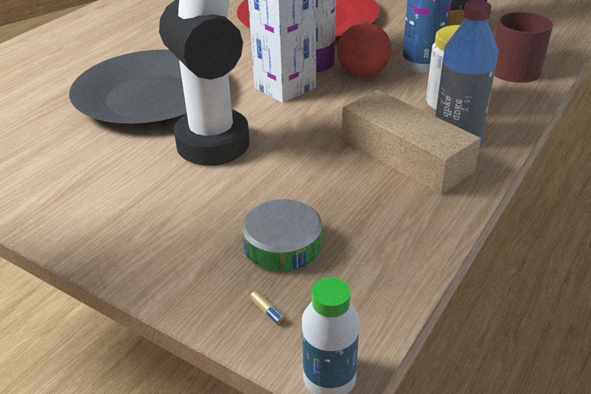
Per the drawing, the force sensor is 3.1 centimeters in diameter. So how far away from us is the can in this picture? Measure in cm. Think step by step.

Actual size ≈ 8.2 cm
Edges: (242, 235), (322, 235)
Apparent size = 322 - 242 = 80 px
Focal length ≈ 640 px
Distance = focal length · actual size / apparent size = 640 · 8.2 / 80 = 65.6 cm
